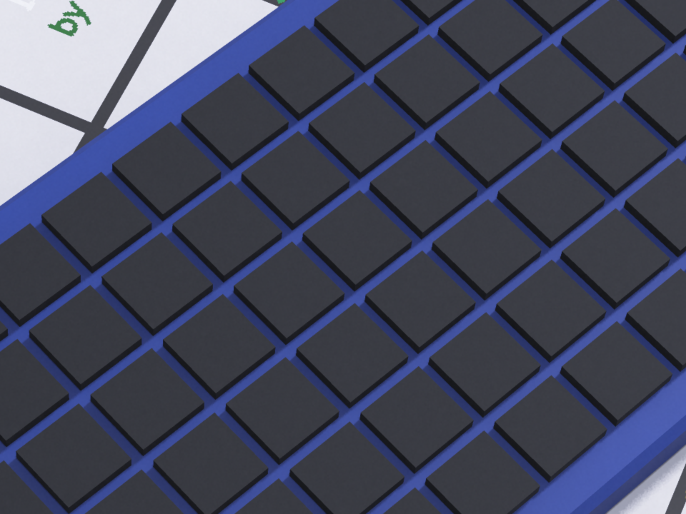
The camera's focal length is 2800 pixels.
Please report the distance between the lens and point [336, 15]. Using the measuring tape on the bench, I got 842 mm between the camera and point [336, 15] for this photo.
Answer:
842 mm
